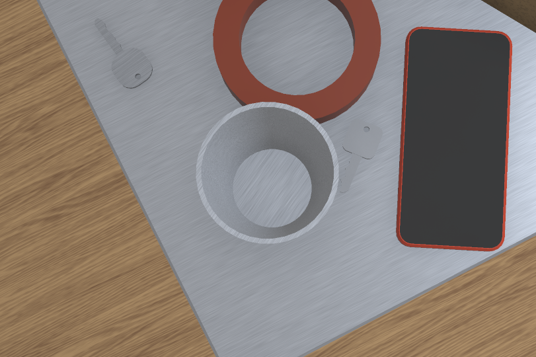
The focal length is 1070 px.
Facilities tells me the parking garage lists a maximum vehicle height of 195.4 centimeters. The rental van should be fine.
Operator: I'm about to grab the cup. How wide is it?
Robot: around 8.3 centimeters
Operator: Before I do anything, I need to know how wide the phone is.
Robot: around 7.2 centimeters
